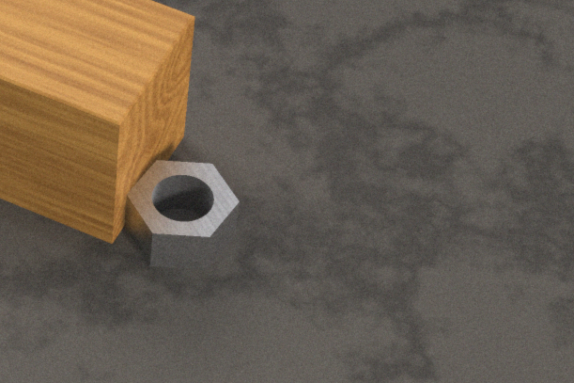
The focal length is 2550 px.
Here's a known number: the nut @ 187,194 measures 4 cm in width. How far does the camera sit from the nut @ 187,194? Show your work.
Actual span ≈ 4.0 cm (given)
Endpoints: (125, 211), (236, 218)
Span in pixels = √((236 - 125)² + (218 - 211)²) = 111 px
Depth = focal length × actual span / span in pixels = 2550 × 4.0 / 111 = 91.9 cm
